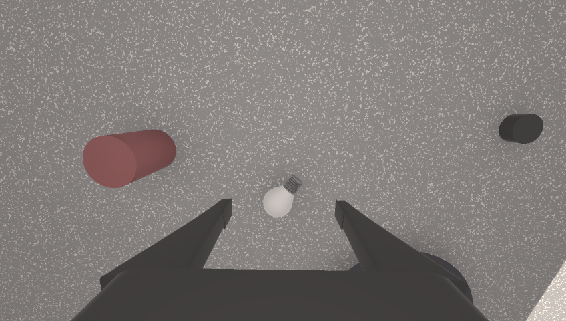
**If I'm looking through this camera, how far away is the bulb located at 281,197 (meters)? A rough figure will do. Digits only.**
0.18

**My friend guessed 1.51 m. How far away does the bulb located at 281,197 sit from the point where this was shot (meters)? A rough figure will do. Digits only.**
0.18

